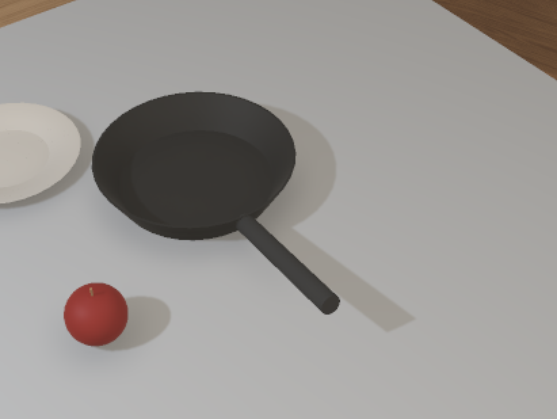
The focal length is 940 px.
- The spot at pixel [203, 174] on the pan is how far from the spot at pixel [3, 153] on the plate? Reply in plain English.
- The Euclidean distance from the spot at pixel [3, 153] on the plate to the spot at pixel [203, 174] on the pan measures 10.1 inches.
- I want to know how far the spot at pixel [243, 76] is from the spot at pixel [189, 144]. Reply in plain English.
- The segment joining the spot at pixel [243, 76] and the spot at pixel [189, 144] has a length of 6.3 inches.
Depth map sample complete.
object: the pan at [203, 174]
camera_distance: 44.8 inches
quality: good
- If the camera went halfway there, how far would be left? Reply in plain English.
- That comes to 22.4 inches.
